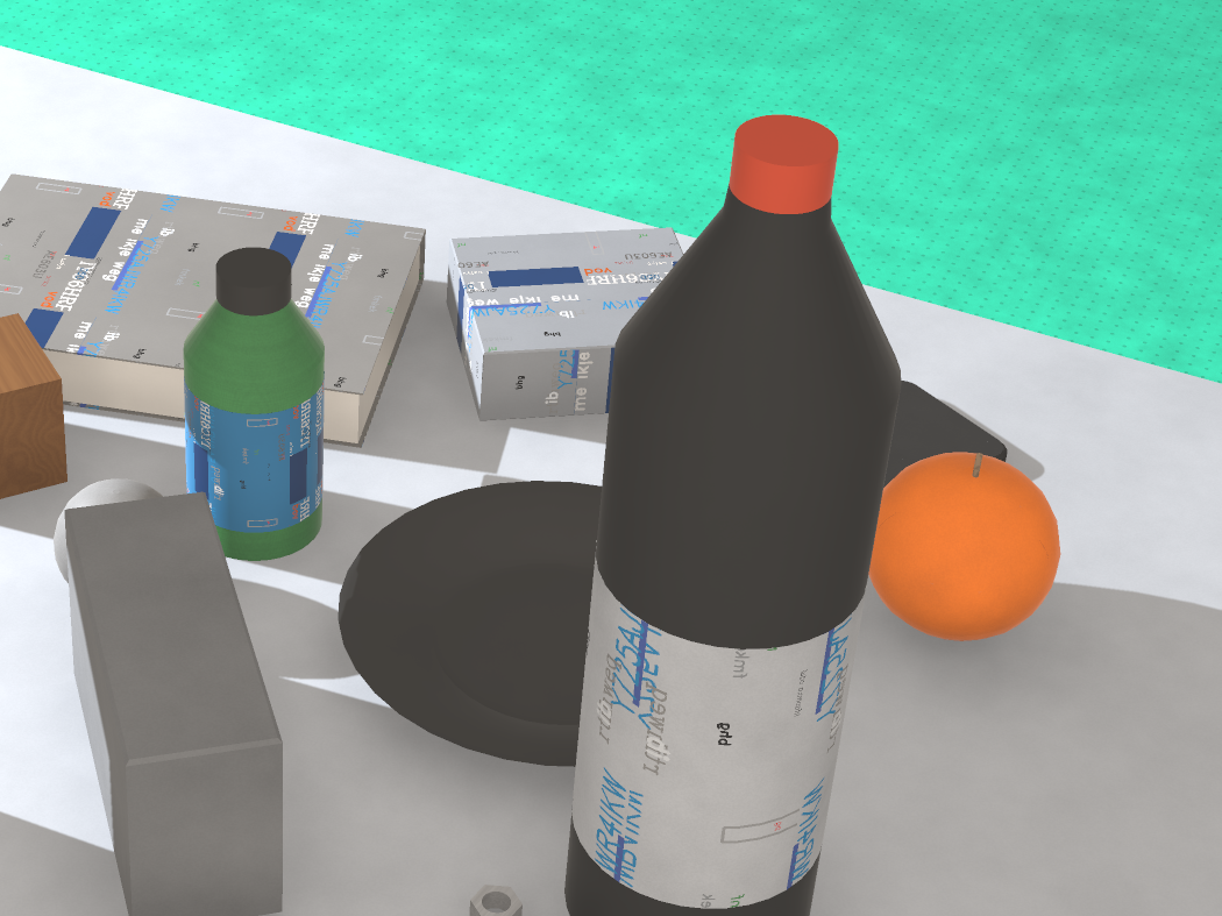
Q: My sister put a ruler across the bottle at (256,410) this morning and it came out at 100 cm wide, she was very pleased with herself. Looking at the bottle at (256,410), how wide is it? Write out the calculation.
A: 100 cm can't be right, so I'll go by the picture.
Distance from the camera ≈ 106.5 cm
Edges: (184, 403), (322, 403)
Size in pixels = 322 − 184 = 138 px
Focal length ≈ 2650 px
Real size = distance from the camera × size in pixels ÷ focal length = 106.5 × 138 ÷ 2650 = 5.5 cm
